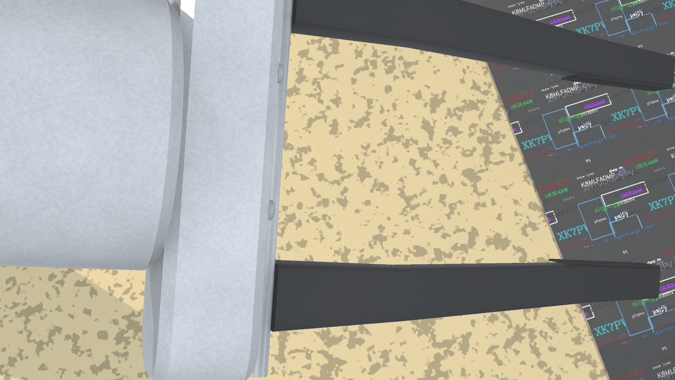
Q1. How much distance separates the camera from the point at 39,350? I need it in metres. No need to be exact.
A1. 0.47

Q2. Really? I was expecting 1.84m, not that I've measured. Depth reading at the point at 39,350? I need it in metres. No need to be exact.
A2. 0.47

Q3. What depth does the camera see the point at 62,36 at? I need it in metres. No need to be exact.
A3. 0.18

